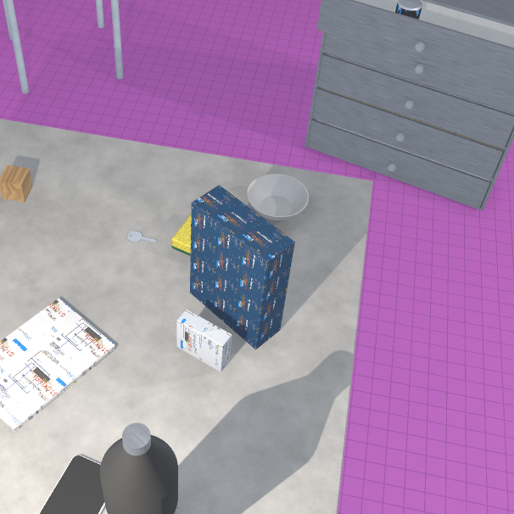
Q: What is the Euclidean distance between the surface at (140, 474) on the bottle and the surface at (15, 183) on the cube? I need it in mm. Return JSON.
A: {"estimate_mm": 762}
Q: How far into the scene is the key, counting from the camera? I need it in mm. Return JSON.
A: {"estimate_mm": 1415}
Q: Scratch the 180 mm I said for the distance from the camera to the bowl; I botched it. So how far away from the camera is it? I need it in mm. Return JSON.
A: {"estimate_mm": 1496}
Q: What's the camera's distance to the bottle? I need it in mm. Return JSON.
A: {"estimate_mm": 830}
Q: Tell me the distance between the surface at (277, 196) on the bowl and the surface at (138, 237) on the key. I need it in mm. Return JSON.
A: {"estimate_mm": 286}
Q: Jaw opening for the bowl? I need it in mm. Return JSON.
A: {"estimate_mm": 114}
